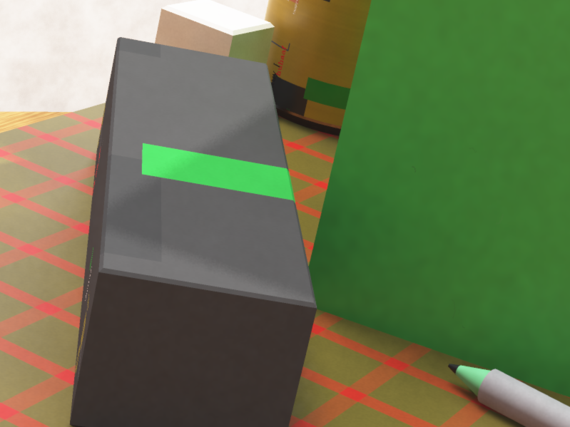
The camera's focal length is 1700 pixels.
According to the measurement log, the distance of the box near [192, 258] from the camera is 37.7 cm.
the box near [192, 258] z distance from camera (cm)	37.7
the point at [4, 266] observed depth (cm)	44.6
